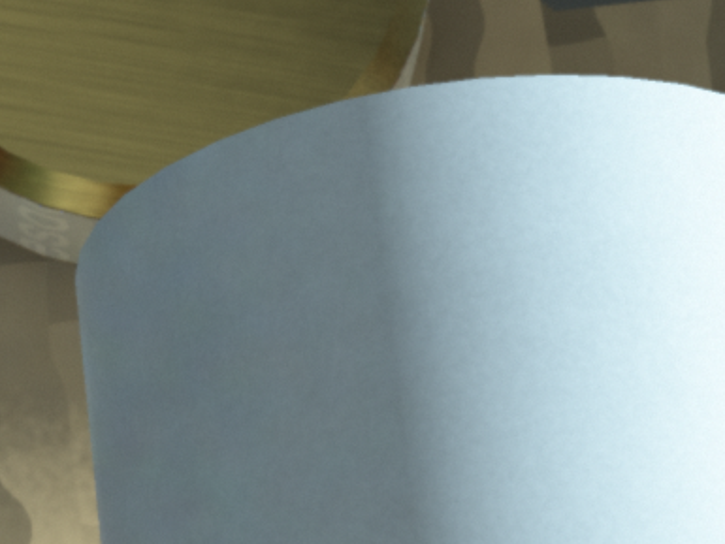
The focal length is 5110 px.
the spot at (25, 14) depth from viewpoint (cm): 73.5
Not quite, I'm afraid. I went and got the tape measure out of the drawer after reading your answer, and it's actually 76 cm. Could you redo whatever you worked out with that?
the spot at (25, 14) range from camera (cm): 76
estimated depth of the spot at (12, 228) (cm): 77.6
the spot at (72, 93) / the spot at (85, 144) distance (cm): 0.8
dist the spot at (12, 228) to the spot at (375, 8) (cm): 6.5
